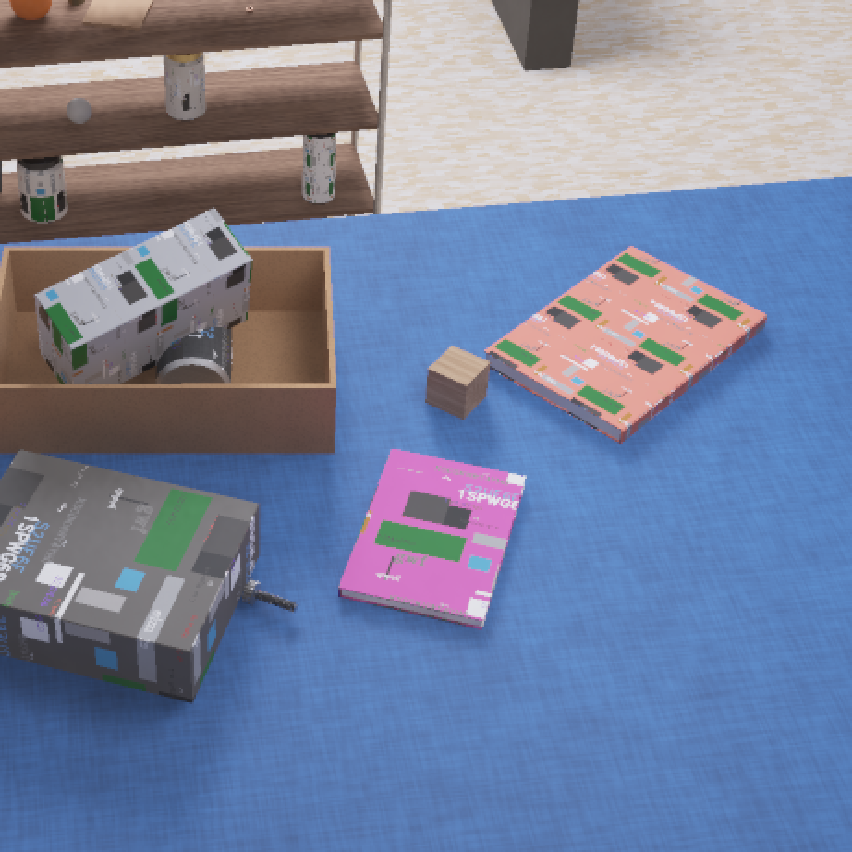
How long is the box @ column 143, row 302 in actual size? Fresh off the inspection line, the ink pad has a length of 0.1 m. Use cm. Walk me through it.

Depth ≈ 151.9 cm
Endpoints: (43, 356), (246, 255)
Size in pixels = √((246 − 43)² + (356 − 255)²) = 227 px
Focal length ≈ 1770 px
Physical size = depth × size in pixels ÷ focal length = 151.9 × 227 ÷ 1770 = 19.5 cm
